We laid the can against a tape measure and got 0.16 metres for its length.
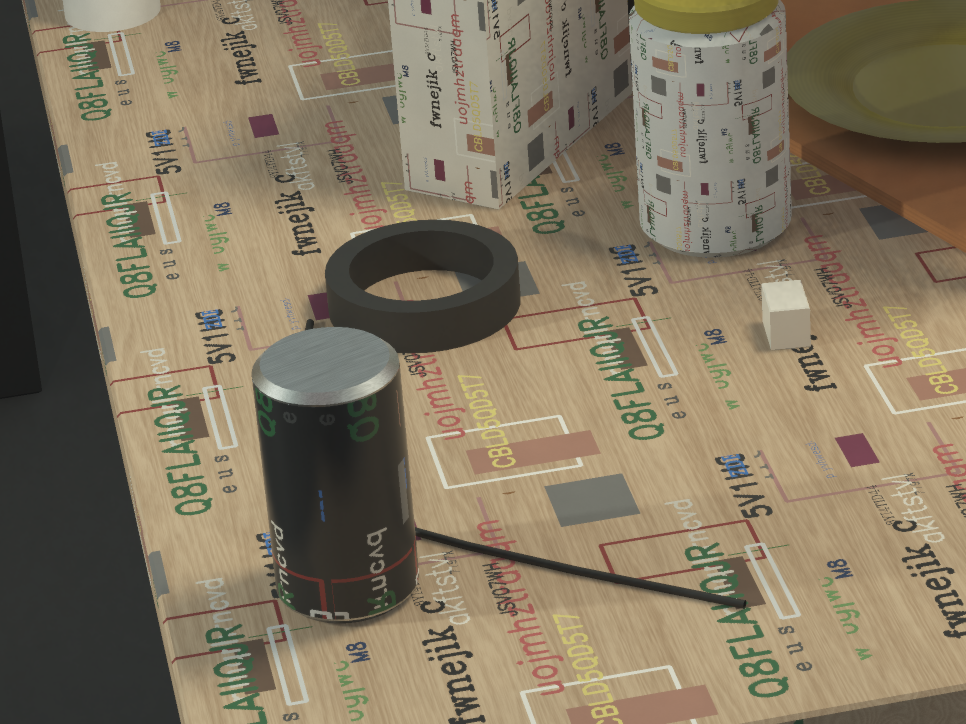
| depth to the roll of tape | 2.27 metres |
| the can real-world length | 0.16 metres |
